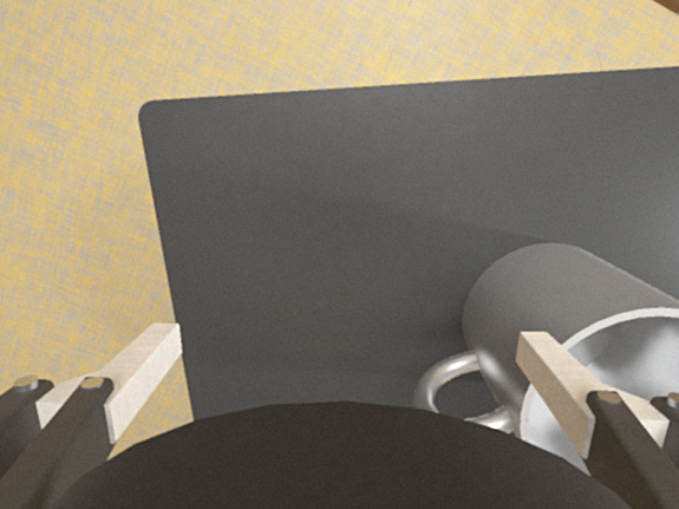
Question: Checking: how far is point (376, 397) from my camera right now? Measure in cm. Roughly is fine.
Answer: 26 cm

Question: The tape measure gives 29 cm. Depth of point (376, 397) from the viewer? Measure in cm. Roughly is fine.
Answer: 29 cm

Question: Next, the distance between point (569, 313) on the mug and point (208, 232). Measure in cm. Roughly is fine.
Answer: 19 cm

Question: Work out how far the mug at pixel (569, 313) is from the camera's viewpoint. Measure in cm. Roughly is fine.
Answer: 19 cm

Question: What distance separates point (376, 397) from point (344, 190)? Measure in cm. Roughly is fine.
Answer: 14 cm

